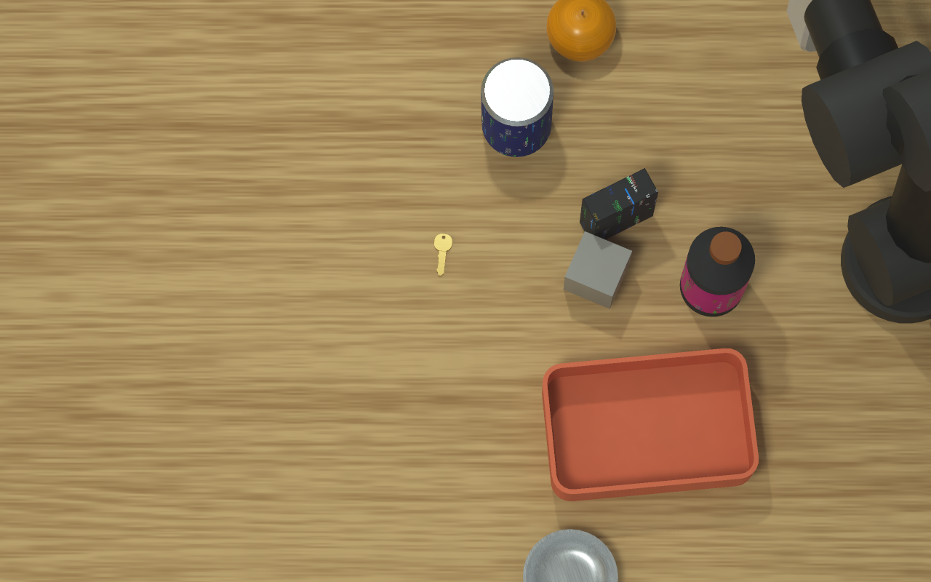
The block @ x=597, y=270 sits 224 centimeters from the camera.
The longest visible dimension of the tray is 21 centimeters.
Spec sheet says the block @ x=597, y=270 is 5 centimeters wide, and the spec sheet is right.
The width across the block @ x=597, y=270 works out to 5 centimeters.
